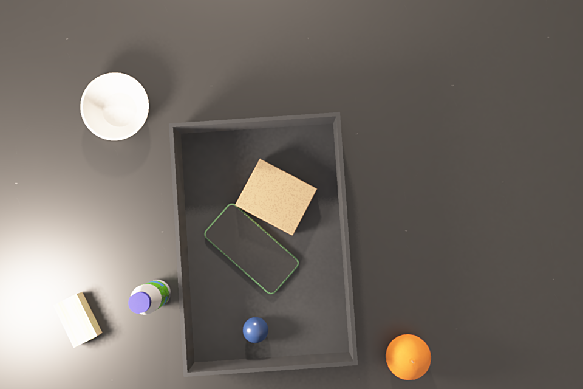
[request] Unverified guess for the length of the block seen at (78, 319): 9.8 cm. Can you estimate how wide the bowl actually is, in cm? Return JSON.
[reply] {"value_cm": 10.7}
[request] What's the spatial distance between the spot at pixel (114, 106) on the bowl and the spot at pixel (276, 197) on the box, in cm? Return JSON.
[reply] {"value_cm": 30.4}
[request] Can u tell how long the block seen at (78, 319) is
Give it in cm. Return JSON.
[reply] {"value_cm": 7.3}
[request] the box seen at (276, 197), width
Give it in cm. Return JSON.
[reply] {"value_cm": 10}
